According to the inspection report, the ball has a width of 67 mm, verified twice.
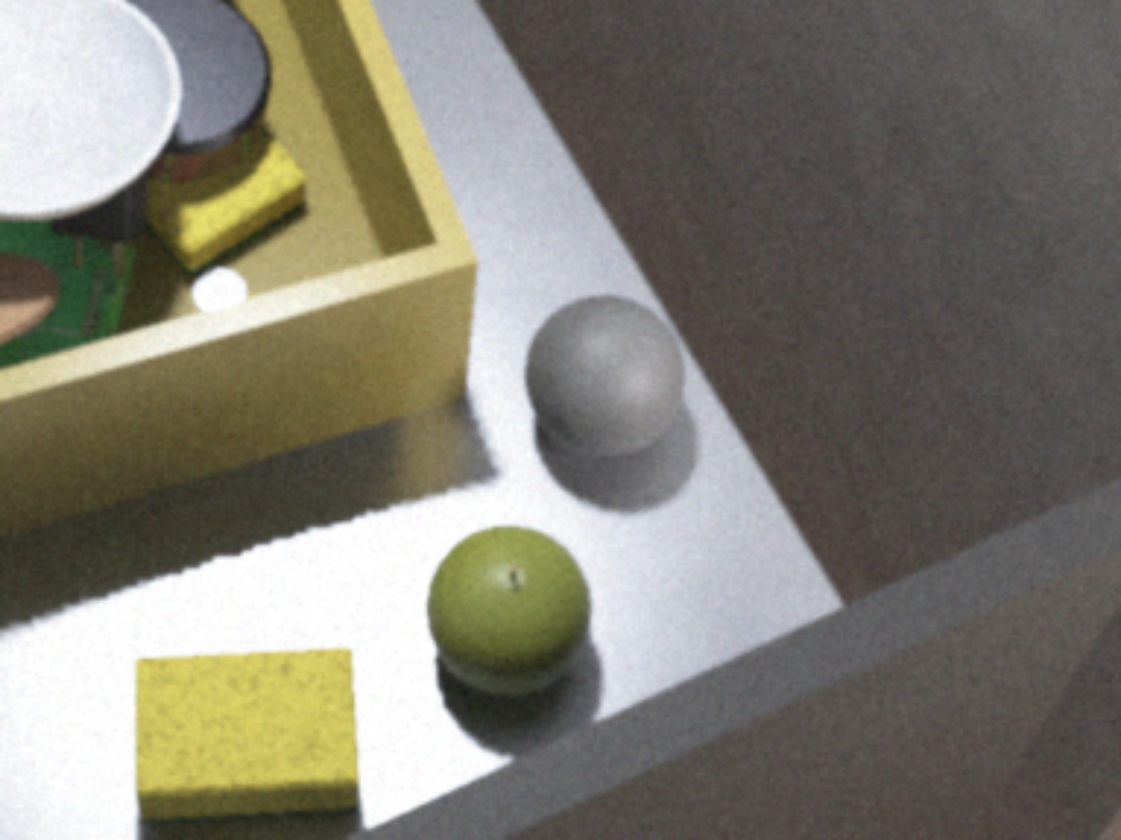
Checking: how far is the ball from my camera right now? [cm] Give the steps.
Real size = 6.7 cm (from the question)
Edge pixels: (525, 376), (683, 376)
Apparent size = 683 - 525 = 158 px
Focal length: about 2580 px
Depth = focal length * real size / apparent size = 2580 * 6.7 / 158 = 109.4 cm
